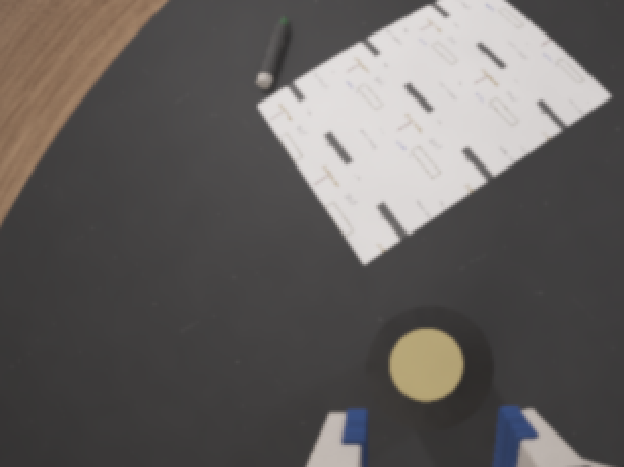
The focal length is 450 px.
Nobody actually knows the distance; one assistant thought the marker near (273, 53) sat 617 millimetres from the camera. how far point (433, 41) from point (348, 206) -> 204 millimetres
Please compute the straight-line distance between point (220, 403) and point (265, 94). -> 310 millimetres
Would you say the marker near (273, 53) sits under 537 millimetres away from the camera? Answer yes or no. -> Yes
